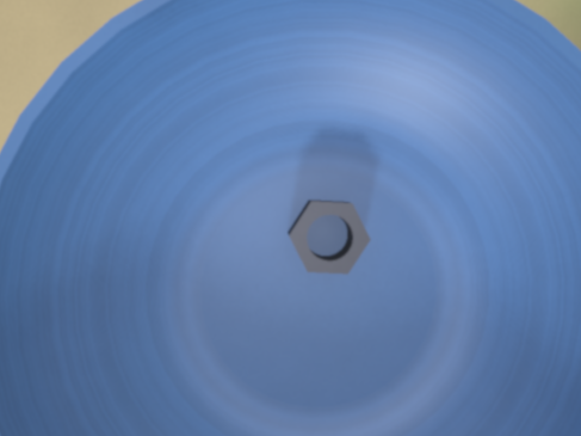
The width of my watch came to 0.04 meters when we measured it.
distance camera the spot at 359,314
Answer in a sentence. The camera sees the spot at 359,314 at a depth of 0.164 meters.
